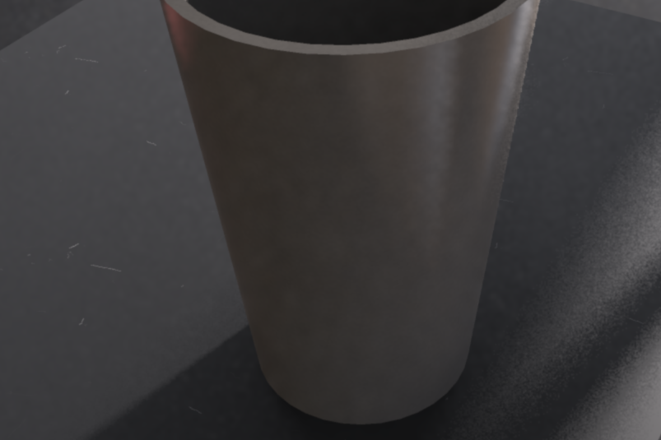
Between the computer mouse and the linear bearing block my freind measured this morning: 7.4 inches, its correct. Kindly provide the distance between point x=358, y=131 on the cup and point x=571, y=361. approximately 4 inches
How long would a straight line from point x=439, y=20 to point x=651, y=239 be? approximately 3.8 inches
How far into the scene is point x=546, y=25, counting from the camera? approximately 15.1 inches
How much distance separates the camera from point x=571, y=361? approximately 10.3 inches
